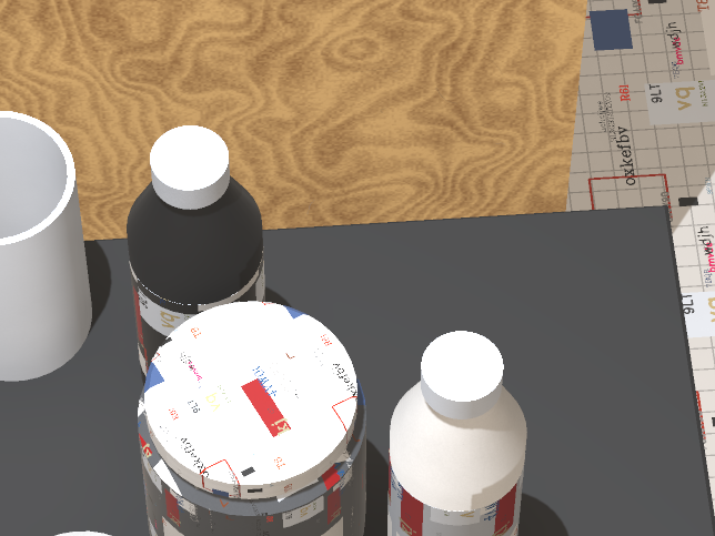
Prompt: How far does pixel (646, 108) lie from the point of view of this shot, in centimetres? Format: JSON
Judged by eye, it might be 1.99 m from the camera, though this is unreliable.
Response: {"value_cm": 228}

